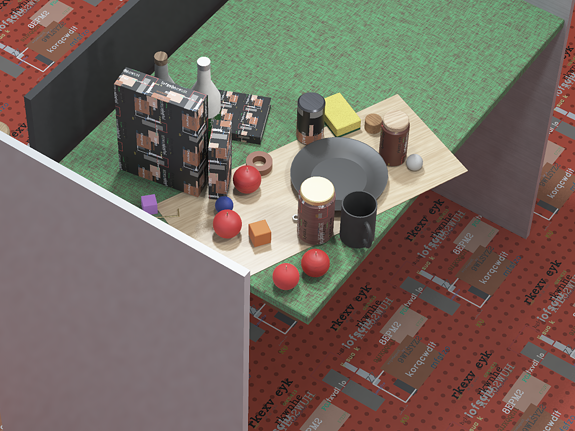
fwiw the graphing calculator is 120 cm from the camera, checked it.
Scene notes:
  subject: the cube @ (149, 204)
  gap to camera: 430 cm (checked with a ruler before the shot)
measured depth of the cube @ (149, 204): 430 cm.
